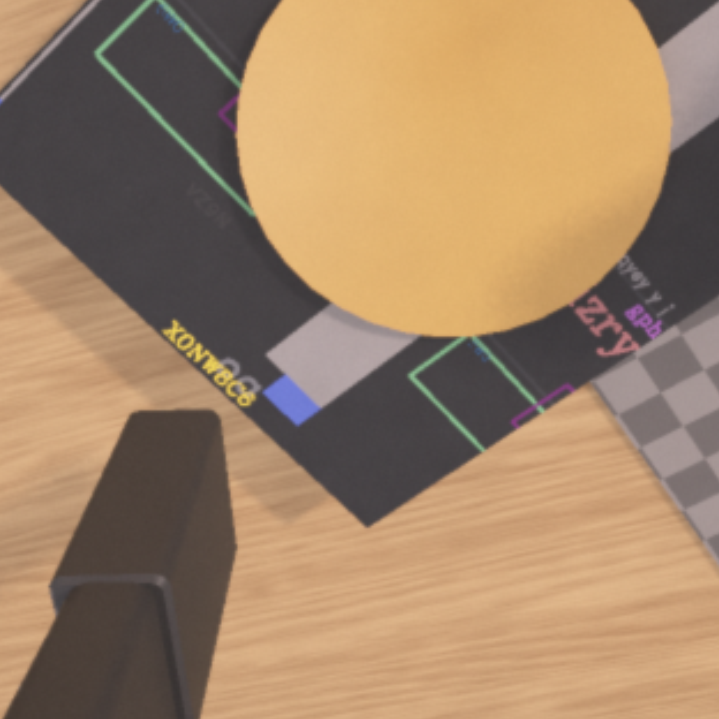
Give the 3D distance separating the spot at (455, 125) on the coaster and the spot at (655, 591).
15.8 cm

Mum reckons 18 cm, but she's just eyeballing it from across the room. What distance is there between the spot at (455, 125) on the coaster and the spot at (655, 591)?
15.8 cm

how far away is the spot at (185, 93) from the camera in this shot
17.1 cm

